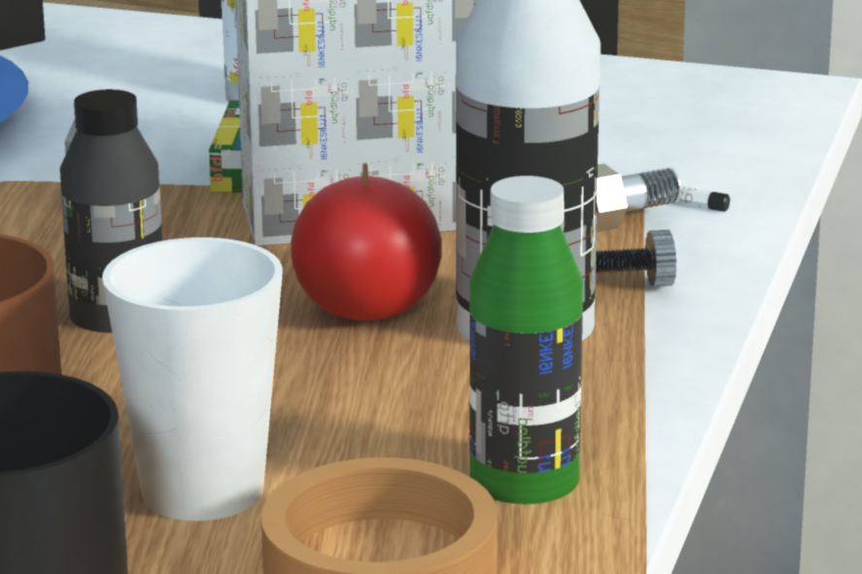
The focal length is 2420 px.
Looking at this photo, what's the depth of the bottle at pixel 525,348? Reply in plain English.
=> Looks like 99.8 cm.
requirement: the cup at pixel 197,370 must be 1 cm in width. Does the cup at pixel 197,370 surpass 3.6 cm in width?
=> yes
